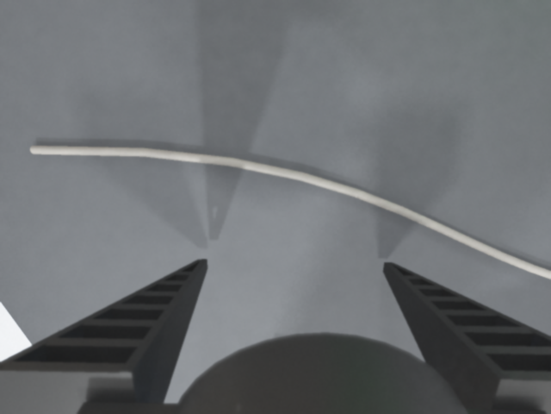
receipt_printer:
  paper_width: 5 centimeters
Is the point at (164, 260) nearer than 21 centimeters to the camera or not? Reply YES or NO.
YES
